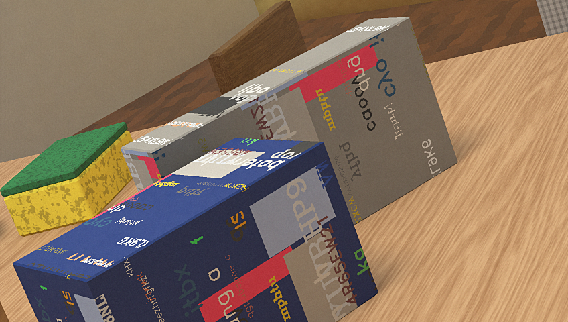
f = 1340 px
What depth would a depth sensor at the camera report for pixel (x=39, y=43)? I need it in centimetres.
451.7
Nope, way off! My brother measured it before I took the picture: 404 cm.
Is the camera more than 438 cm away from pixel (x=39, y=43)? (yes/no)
No.
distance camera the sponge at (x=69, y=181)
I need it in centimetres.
79.2
